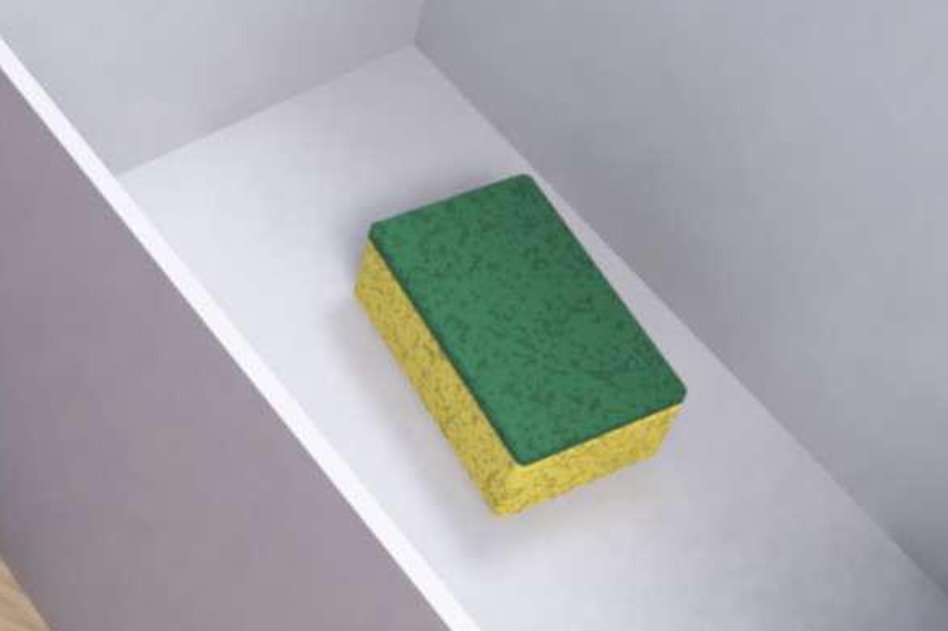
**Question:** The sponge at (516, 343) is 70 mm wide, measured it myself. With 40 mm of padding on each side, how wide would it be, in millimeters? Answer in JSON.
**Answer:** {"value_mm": 150}

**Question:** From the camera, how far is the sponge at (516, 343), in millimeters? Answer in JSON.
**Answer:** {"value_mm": 577}

